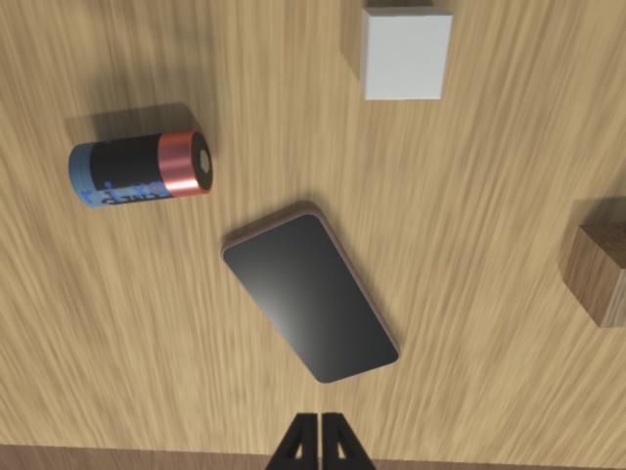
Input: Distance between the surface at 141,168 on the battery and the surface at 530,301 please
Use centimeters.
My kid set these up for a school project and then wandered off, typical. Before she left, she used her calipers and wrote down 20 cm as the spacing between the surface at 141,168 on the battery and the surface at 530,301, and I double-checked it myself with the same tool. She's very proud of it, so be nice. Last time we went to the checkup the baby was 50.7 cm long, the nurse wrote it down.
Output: No need to estimate: it's 20 cm.
